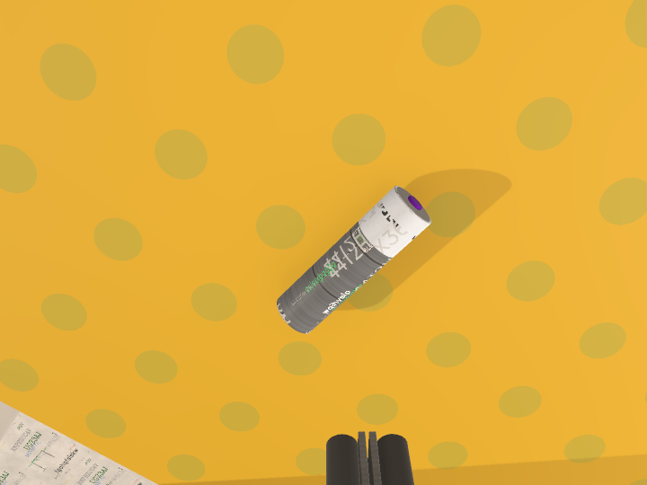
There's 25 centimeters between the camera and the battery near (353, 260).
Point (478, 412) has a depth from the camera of 32 centimeters.
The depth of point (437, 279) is 28 centimeters.
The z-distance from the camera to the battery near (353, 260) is 25 centimeters.
